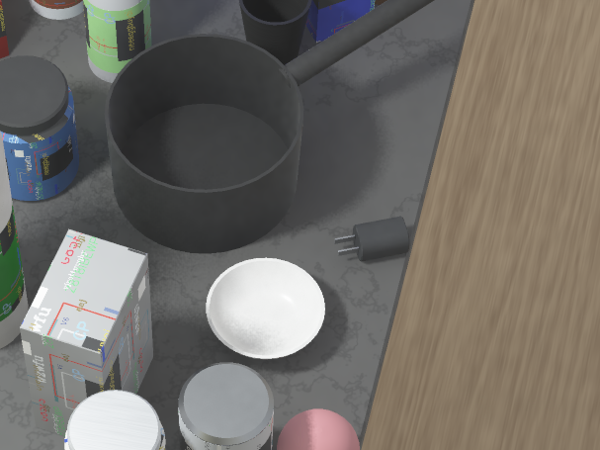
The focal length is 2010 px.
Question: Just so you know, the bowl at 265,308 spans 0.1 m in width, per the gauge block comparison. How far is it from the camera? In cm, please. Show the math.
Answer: True size ≈ 10.0 cm (given)
Endpoints: (206, 308), (324, 308)
Size in the image = 324 − 206 = 118 px
Distance = focal length × true size / size in the image = 2010 × 10.0 / 118 = 170.3 cm
